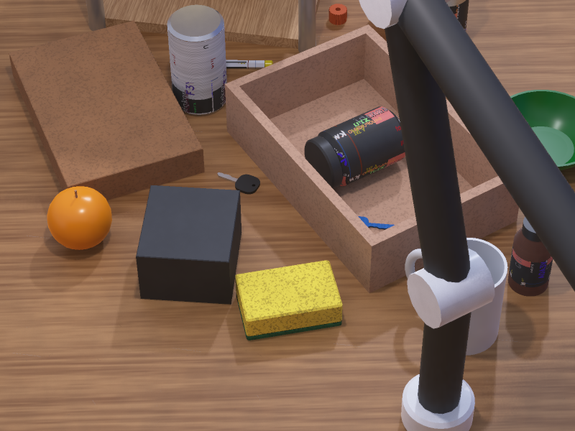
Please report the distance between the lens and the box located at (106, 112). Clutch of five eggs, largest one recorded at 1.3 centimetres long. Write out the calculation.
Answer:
Real span ≈ 16.5 cm
Edge pixels: (41, 140), (169, 85)
Span in pixels = √((169 - 41)² + (140 - 85)²) = 139 px
Focal length ≈ 1540 px
Distance = focal length · real span / span in pixels = 1540 · 16.5 / 139 = 182.8 cm
